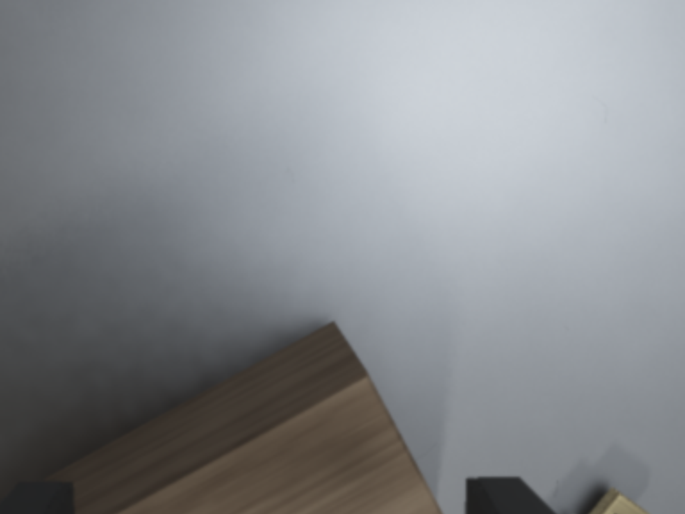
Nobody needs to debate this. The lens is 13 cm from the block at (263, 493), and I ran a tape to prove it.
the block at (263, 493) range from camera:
13 cm
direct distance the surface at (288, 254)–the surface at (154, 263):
2.5 cm
